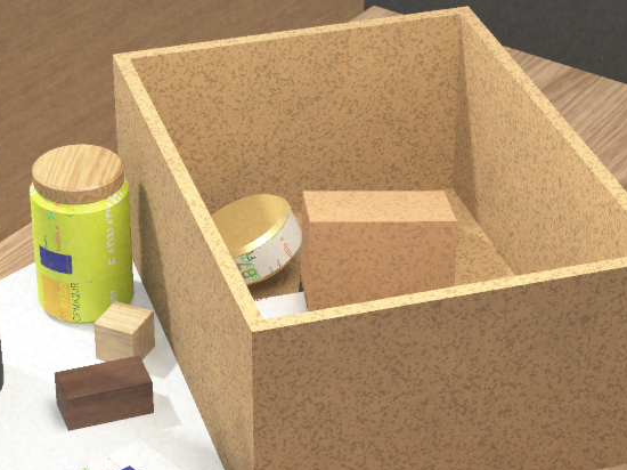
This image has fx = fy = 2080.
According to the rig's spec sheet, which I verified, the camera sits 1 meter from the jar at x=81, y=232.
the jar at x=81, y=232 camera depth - 1 meter
